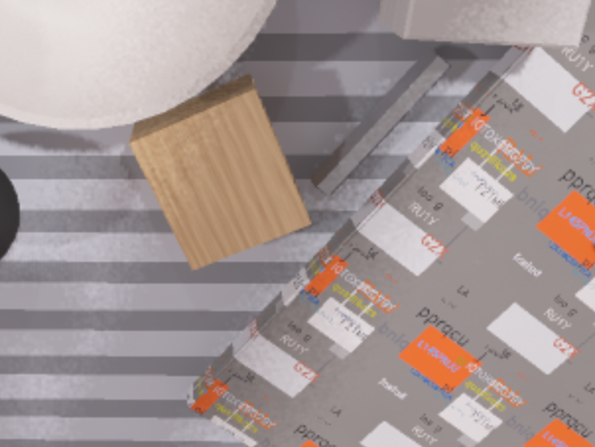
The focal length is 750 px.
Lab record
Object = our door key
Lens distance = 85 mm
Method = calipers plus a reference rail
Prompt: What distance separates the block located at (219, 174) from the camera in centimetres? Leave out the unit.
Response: 22.1

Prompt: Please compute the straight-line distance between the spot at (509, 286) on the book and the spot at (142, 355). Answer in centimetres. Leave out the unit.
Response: 12.7

